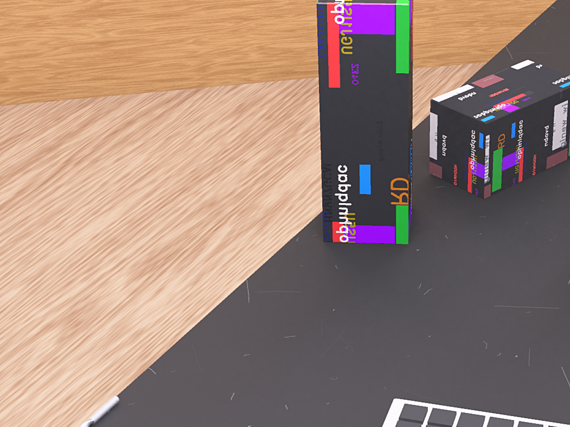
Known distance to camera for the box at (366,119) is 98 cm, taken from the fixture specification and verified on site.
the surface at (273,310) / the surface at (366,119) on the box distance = 14.1 cm
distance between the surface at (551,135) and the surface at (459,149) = 7.6 cm
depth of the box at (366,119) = 98 cm
